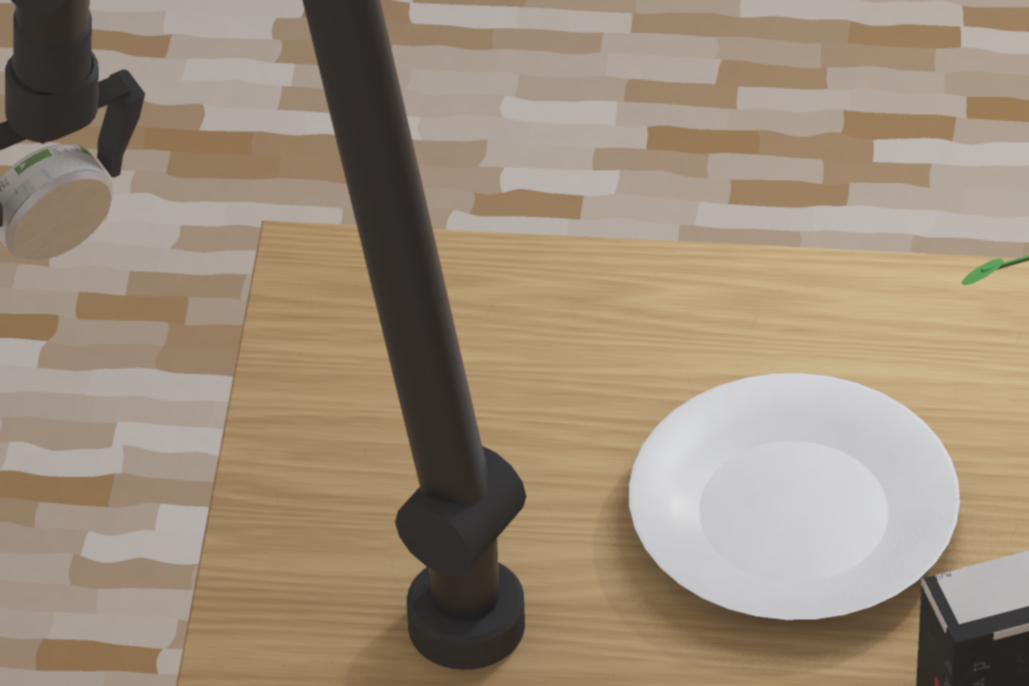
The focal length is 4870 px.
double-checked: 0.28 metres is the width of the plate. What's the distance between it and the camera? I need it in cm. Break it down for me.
True size ≈ 28.0 cm (as stated)
Edges: (630, 496), (958, 496)
Size in the image = 958 − 630 = 328 px
Distance from the camera = focal length × true size / size in the image = 4870 × 28.0 / 328 = 415.7 cm
